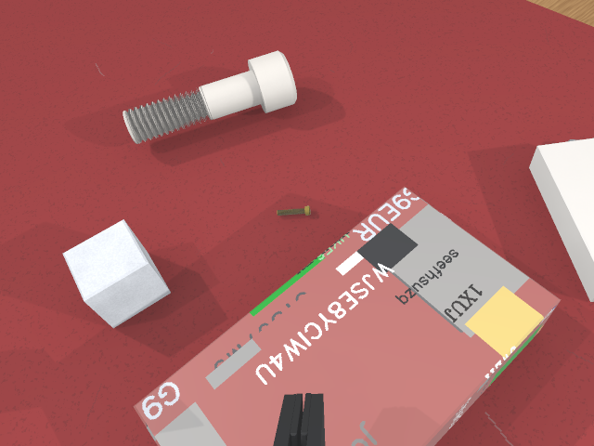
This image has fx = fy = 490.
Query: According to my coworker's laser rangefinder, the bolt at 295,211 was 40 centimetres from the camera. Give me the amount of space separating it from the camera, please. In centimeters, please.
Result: 40
